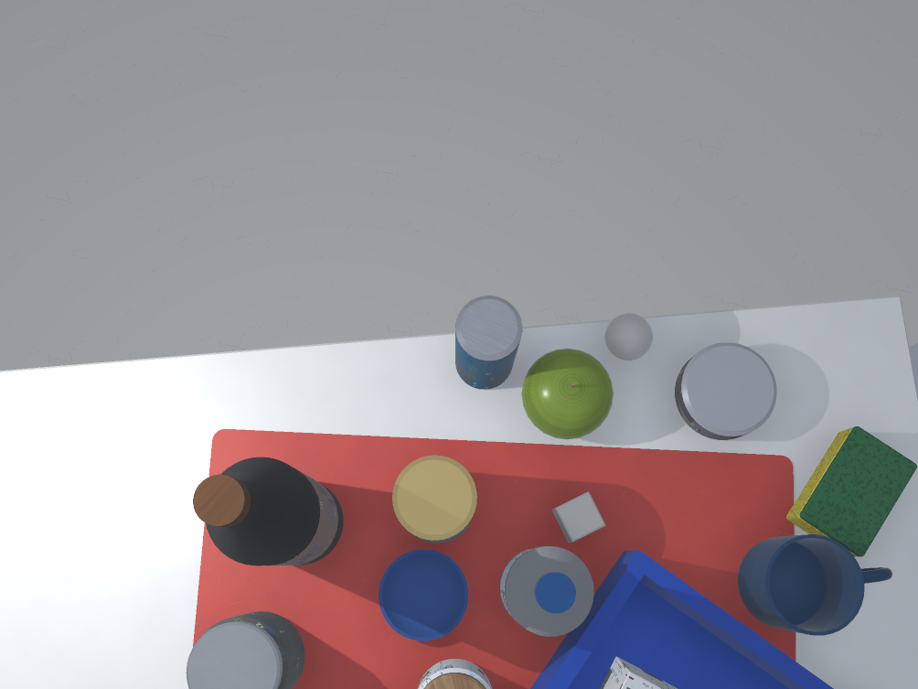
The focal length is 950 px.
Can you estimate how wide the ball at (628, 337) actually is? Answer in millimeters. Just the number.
41
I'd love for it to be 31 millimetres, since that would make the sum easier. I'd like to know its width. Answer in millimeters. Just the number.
41
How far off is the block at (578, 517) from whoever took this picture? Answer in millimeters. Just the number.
819
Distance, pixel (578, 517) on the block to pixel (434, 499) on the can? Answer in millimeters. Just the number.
152
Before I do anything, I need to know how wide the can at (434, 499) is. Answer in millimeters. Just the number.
65
